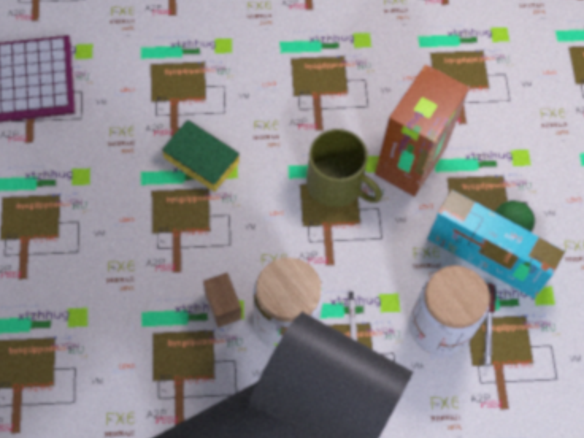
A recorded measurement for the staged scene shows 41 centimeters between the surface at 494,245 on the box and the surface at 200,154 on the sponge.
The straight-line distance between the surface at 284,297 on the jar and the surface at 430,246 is 27.1 centimeters.
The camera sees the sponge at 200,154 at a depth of 131.2 centimeters.
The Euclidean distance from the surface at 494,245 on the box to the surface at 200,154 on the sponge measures 41 centimeters.
